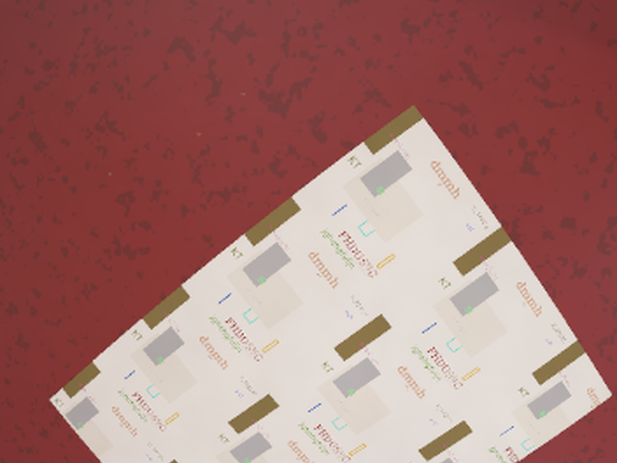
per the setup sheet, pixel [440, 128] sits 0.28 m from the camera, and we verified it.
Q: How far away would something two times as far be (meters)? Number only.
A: 0.56
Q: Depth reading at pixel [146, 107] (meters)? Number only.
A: 0.3
